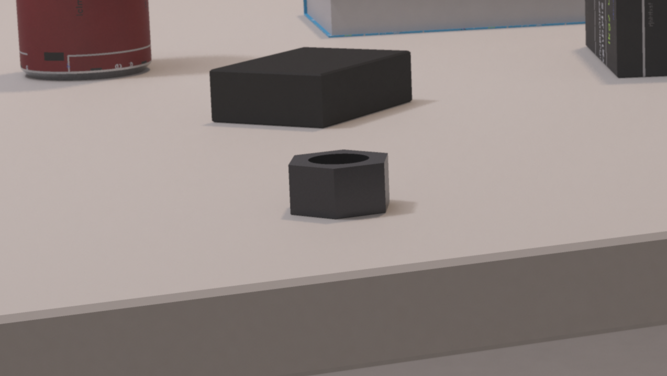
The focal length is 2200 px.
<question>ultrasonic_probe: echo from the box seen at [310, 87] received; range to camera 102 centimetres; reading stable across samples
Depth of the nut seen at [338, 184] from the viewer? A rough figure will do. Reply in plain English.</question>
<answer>That's 81 centimetres.</answer>
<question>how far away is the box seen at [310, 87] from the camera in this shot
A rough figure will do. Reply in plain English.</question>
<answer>According to the information above, 102 centimetres.</answer>
